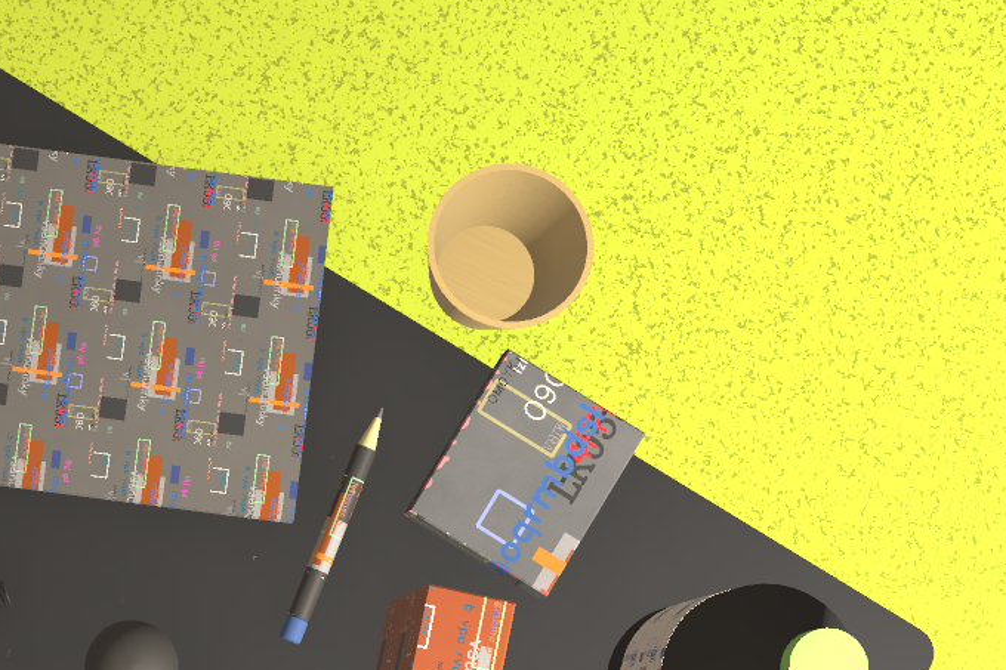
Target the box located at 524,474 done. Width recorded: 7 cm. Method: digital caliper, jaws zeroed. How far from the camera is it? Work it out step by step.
True span = 7.0 cm (your figure)
Opposite edges: (454, 431), (594, 517)
Span in pixels = √((594 - 454)² + (517 - 431)²) = 164 px
Focal length ≈ 3600 px
Distance = focal length × true span / span in pixels = 3600 × 7.0 / 164 = 153.7 cm
